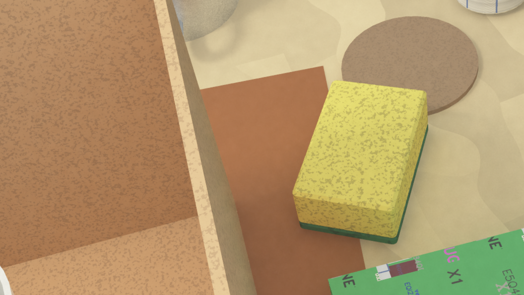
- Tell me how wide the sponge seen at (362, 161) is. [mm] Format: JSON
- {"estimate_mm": 68}
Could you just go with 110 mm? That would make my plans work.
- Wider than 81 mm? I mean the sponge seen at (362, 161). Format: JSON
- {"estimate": false}
